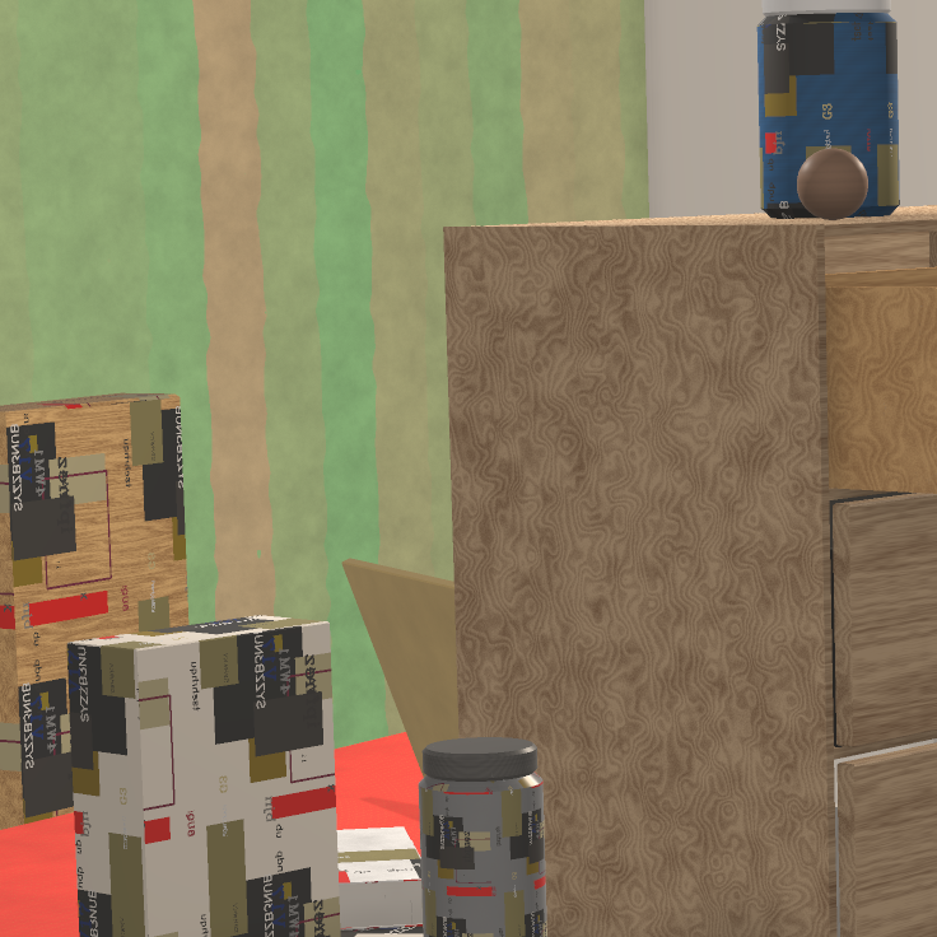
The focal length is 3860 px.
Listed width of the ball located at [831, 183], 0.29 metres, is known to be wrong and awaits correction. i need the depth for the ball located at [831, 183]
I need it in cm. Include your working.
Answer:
Real size ≈ 3.9 cm
Endpoints: (797, 183), (867, 183)
Size in pixels = 867 - 797 = 70 px
Depth = focal length * real size / size in pixels = 3860 * 3.9 / 70 = 215.1 cm
